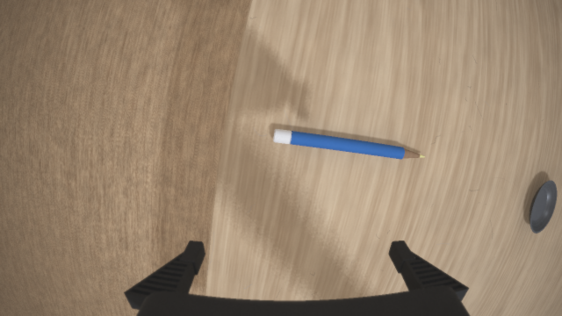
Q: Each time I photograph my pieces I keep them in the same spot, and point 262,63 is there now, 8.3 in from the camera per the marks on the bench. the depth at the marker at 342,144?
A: approximately 8.3 in
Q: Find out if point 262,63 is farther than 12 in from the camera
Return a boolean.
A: false
